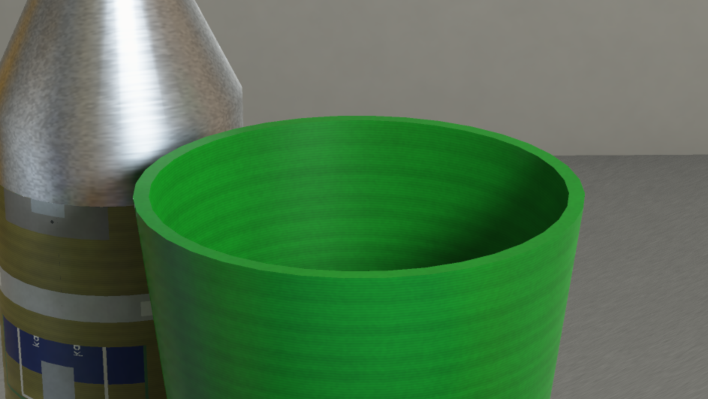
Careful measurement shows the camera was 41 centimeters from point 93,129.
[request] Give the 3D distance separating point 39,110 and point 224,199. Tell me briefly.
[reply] 4.4 centimeters
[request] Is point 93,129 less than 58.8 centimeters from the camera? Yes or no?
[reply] yes
